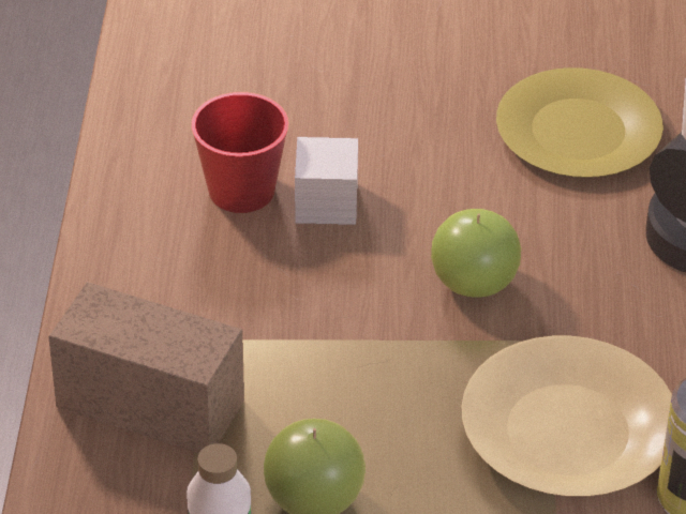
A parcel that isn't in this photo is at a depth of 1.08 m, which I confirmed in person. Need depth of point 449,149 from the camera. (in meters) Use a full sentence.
Seen from the camera, point 449,149 lies at a depth of 2.33 m.
